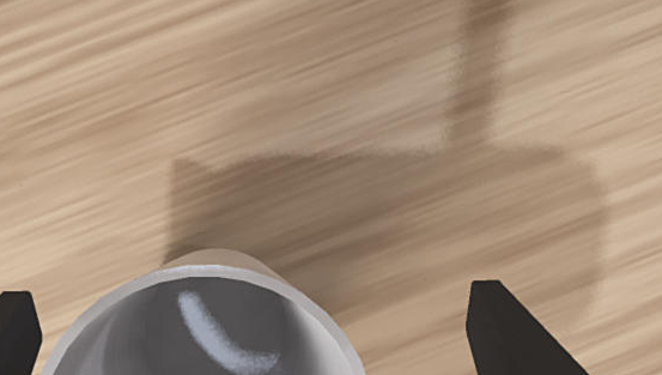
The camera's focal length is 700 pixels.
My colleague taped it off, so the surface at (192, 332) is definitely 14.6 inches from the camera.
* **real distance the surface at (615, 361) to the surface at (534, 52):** 7.2 inches
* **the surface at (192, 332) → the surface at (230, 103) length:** 4.9 inches
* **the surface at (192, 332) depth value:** 14.6 inches
